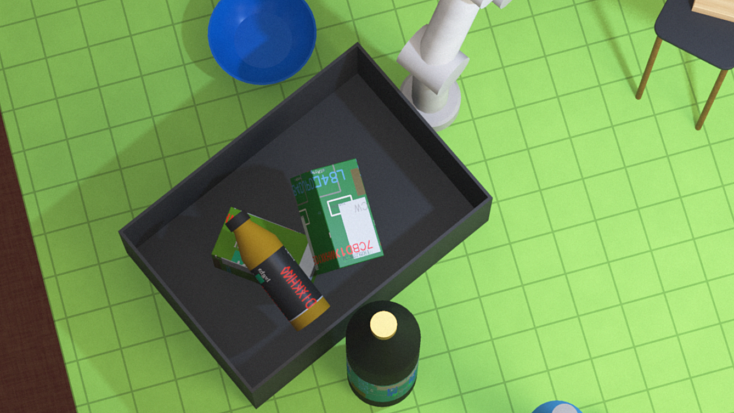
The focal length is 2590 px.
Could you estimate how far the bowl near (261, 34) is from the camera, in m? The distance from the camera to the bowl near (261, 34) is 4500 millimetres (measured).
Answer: The bowl near (261, 34) sits 4.5 metres from the camera.
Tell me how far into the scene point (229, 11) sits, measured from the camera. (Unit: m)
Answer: The camera depth at point (229, 11) is 4.49 metres.
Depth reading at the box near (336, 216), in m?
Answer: Along the camera's viewing axis, the box near (336, 216) is 4.22 metres out.
